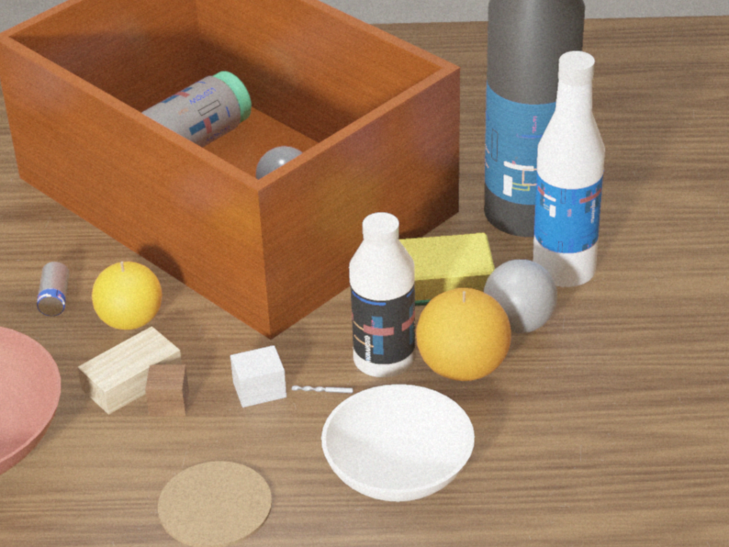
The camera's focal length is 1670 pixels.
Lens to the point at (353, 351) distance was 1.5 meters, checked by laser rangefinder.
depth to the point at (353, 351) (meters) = 1.5
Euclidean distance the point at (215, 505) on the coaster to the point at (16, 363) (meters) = 0.24
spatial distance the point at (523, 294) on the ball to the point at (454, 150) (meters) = 0.2
